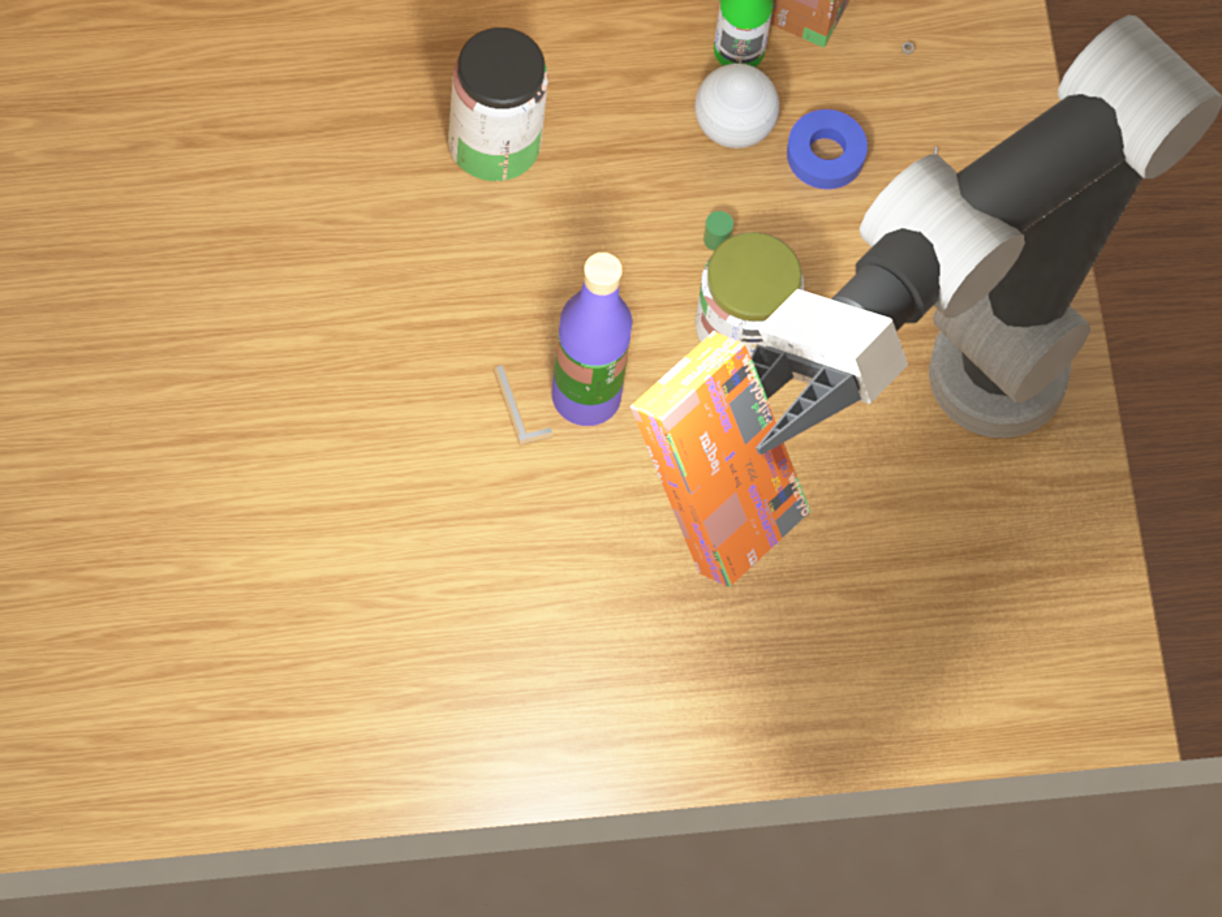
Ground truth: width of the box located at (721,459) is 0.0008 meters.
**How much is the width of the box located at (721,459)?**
About 0.08 meters, going by the photo. Is 0.0008 meters a typo?

